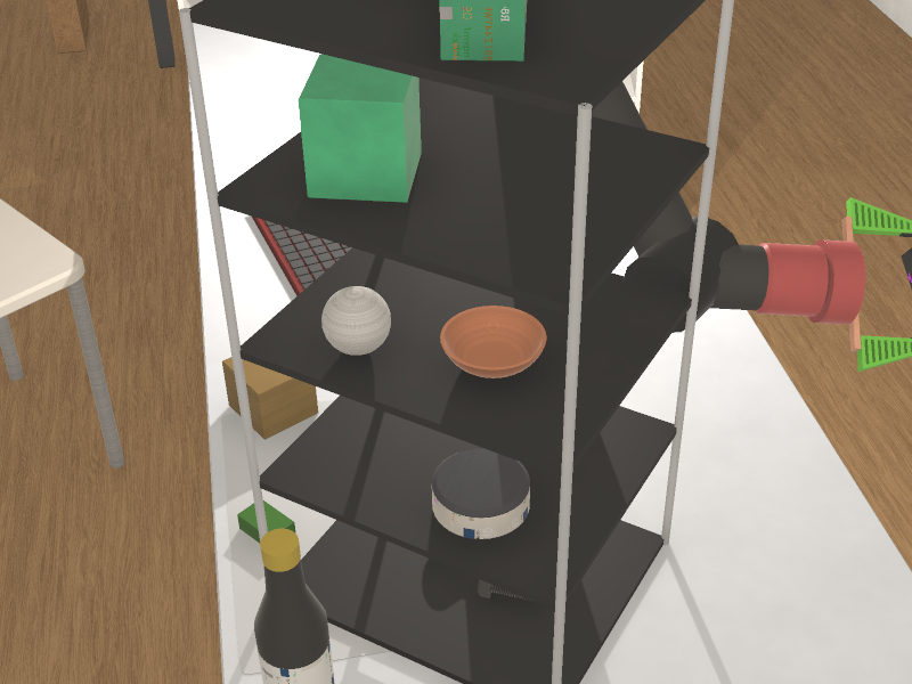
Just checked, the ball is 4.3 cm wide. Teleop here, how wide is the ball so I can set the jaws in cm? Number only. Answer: 4.3
